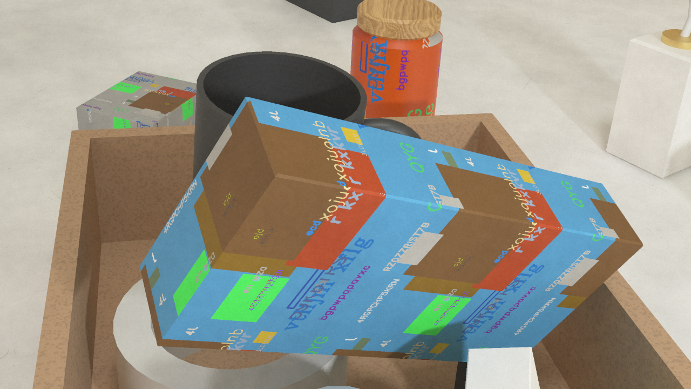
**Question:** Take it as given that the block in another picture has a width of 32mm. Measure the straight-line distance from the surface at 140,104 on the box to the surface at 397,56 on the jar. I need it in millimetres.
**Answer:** 200mm

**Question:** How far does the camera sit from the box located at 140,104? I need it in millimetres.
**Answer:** 676mm

